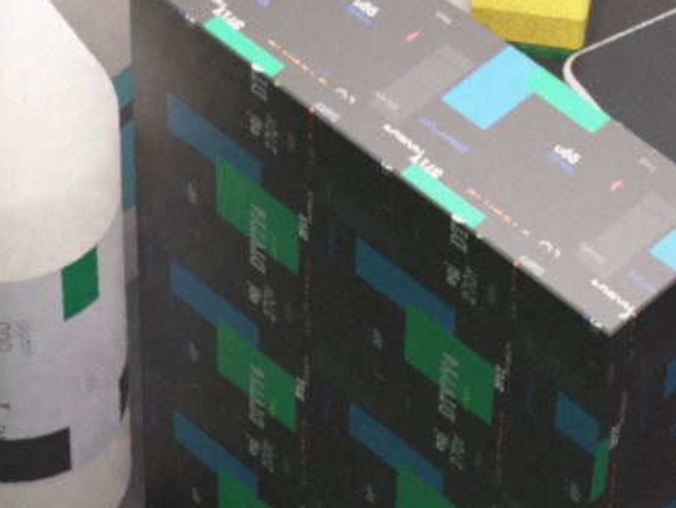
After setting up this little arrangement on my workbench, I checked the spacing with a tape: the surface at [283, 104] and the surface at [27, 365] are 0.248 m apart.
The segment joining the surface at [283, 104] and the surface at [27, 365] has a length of 0.248 m.
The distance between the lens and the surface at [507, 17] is 1.992 m.
